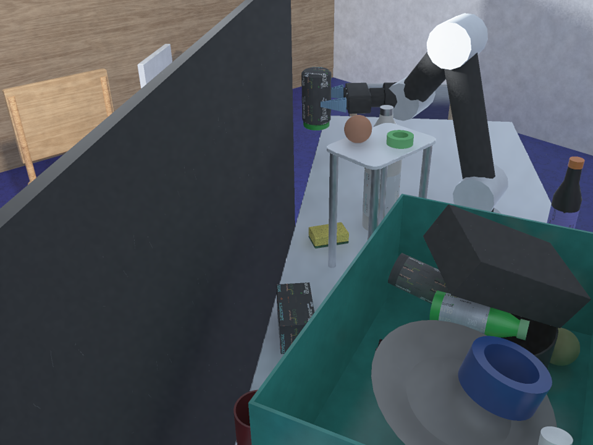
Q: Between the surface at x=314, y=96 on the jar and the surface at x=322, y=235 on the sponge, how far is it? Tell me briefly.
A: approx 38.7 cm
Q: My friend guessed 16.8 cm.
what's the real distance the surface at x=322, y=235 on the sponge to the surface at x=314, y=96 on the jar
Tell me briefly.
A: Looks like 38.7 cm.
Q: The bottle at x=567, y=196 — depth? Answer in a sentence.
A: That's 129.2 cm.
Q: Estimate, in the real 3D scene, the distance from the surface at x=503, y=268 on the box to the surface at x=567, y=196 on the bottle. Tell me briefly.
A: About 55.3 cm.
